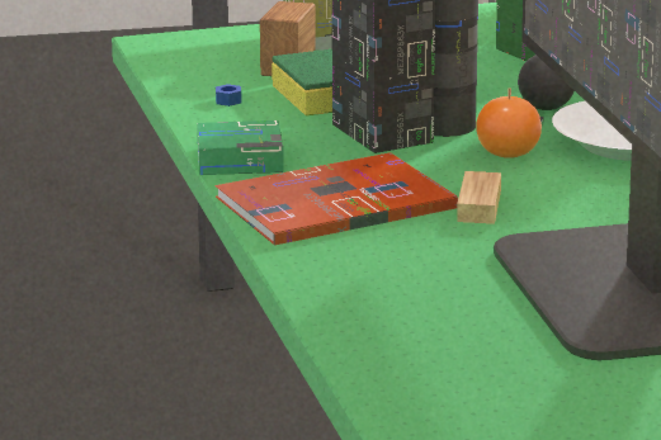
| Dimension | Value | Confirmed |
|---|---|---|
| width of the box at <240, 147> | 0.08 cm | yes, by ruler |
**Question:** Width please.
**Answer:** 0.08 cm can't be right. It looks like about 0.08 metres.

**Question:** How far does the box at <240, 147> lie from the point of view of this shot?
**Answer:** 1.78 metres.

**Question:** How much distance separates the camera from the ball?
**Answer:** 1.91 metres.

